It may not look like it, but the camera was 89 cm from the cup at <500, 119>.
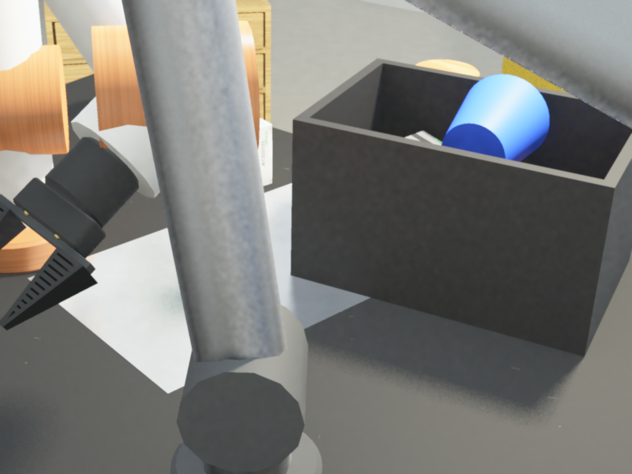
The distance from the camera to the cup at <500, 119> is 89 cm.
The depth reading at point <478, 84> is 95.5 cm.
